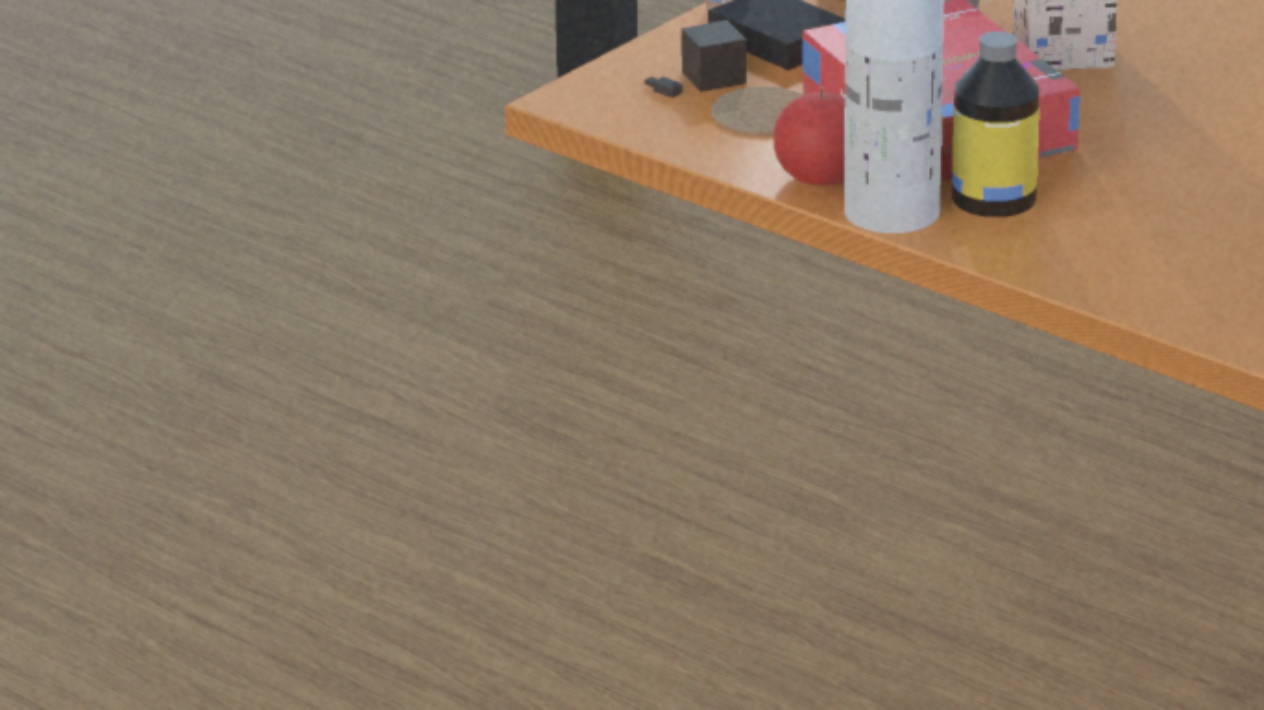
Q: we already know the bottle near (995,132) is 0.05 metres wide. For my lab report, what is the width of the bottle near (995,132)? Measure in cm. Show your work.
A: Real size ≈ 5.0 cm (your figure)
So the width is 5.0 cm.
